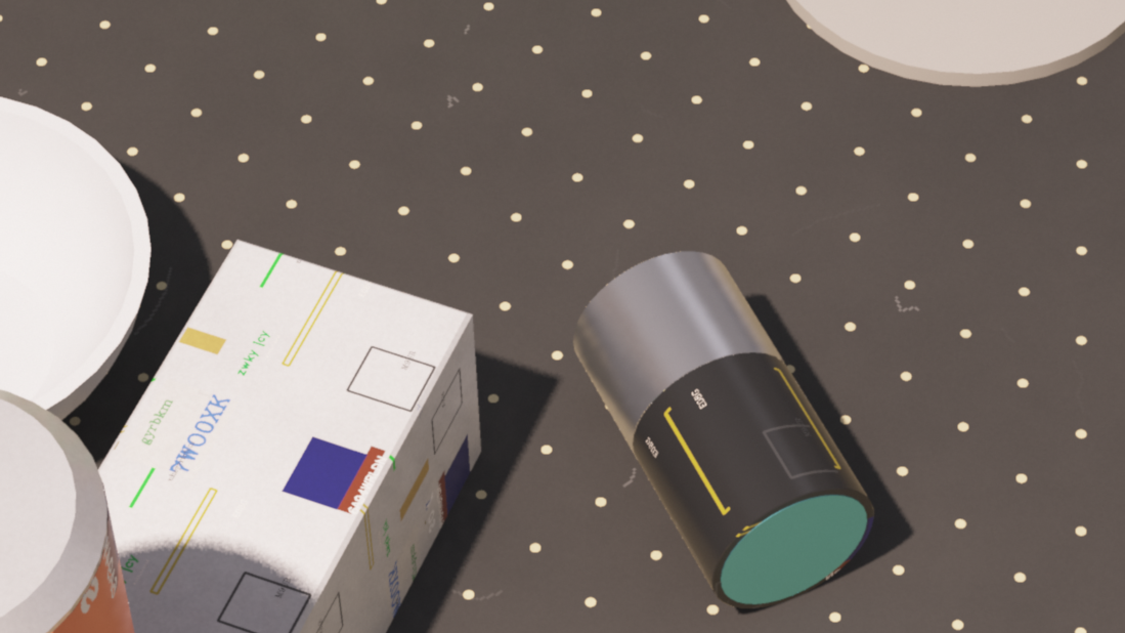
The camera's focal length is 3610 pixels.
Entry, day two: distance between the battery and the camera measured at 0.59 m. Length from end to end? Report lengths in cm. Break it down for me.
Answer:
Distance from the camera ≈ 59.0 cm (as stated)
Edge pixels: (631, 268), (815, 586)
Span in the image = √((815 − 631)² + (586 − 268)²) = 367 px
Physical span = distance from the camera × span in the image / focal length = 59.0 × 367 / 3610 = 6.0 cm
